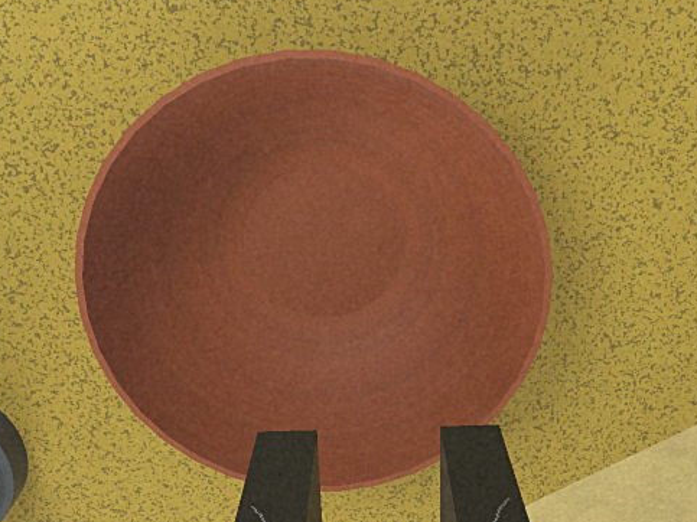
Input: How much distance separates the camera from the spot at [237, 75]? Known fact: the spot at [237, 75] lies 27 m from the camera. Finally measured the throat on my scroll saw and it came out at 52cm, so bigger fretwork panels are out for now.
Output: About 27cm, going by the photo. Is 27 m a typo?
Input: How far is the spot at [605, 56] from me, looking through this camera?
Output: I'd say 31.8cm.
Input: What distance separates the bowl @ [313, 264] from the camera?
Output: It's 35cm away.
